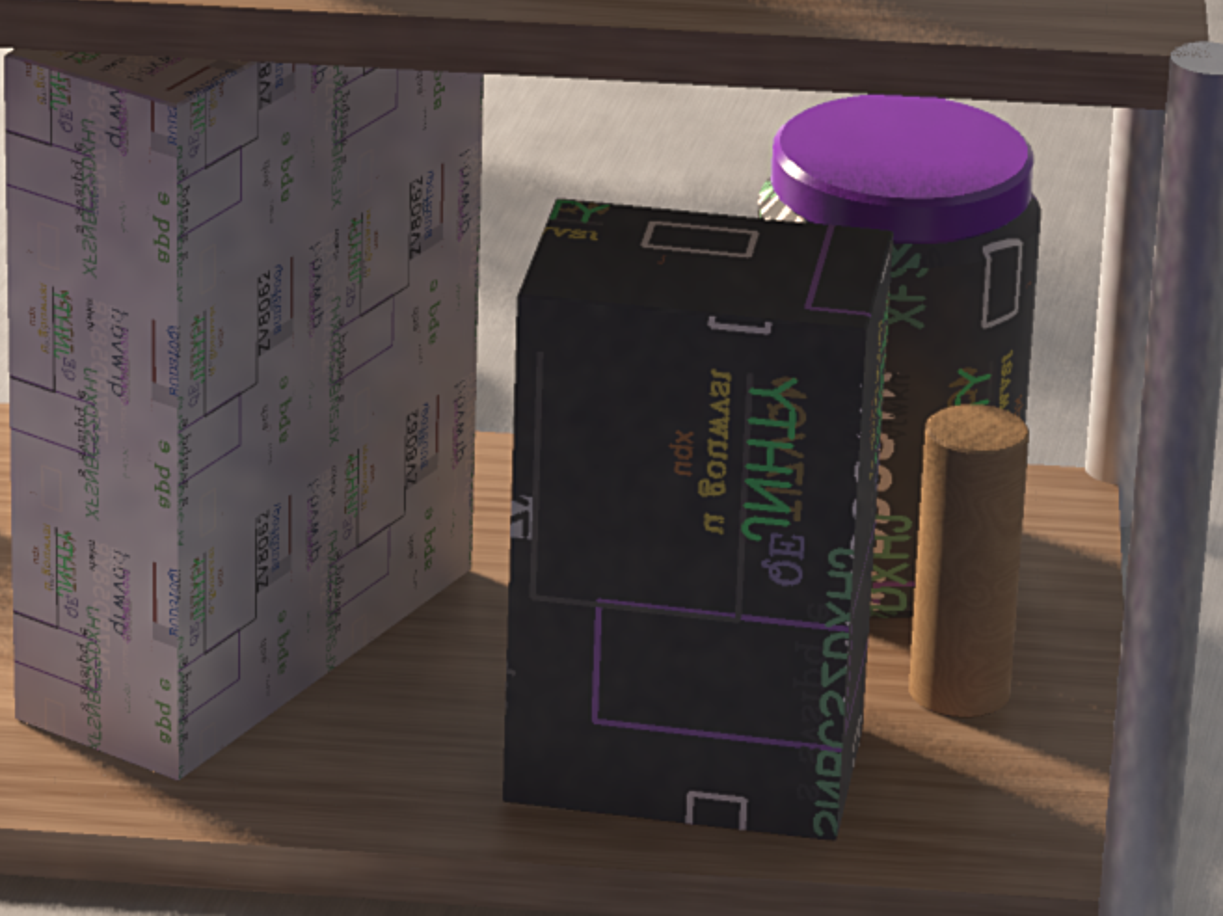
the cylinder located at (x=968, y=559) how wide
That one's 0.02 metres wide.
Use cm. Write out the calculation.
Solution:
Actual size = 2.0 cm (as stated)
No estimate is needed, so the answer is 2.0 cm.
